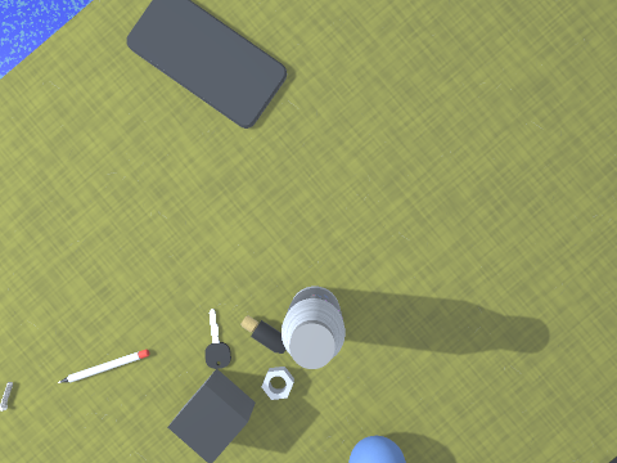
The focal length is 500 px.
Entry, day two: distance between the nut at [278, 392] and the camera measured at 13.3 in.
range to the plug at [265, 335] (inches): 13.1
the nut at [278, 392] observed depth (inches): 13.3
